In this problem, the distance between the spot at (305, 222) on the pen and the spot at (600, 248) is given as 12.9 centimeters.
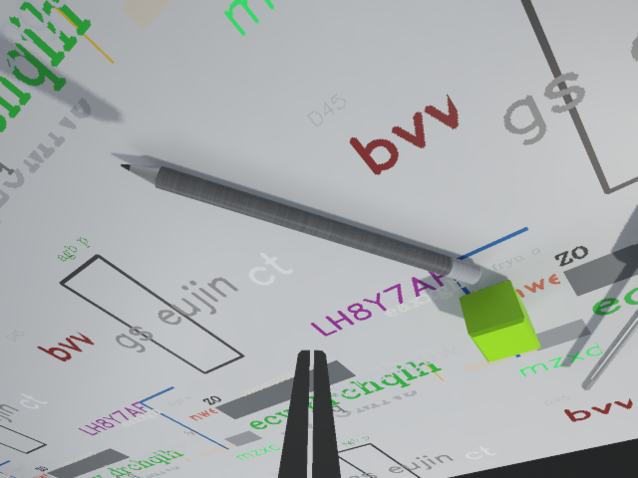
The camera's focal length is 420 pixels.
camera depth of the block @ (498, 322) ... 18.6 centimeters
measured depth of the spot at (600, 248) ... 18.4 centimeters
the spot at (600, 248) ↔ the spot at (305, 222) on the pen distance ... 12.9 centimeters
